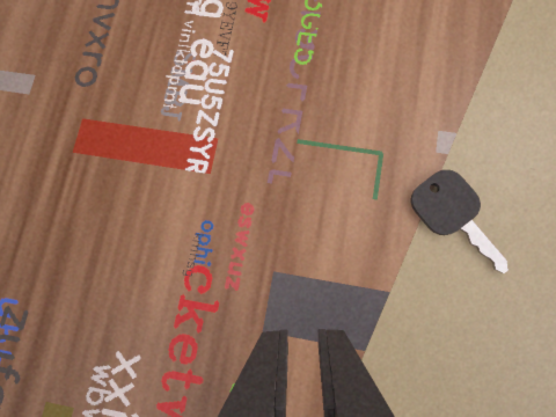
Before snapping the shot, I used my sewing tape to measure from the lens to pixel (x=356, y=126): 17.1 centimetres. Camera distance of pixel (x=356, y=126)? 17.1 centimetres
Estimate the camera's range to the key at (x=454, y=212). About 15.5 centimetres
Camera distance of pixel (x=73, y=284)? About 17.1 centimetres
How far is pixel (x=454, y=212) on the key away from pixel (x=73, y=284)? About 16.8 centimetres
